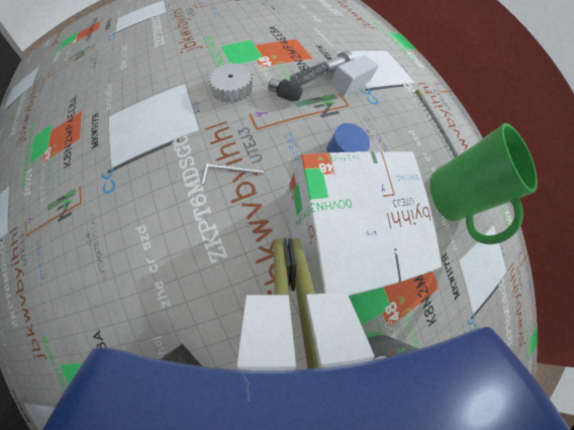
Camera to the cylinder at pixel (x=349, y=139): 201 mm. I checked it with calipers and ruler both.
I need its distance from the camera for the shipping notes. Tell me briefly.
Depth: 201 mm.
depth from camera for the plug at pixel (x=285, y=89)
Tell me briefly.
The depth is 217 mm.
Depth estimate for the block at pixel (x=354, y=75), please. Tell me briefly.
The depth is 218 mm.
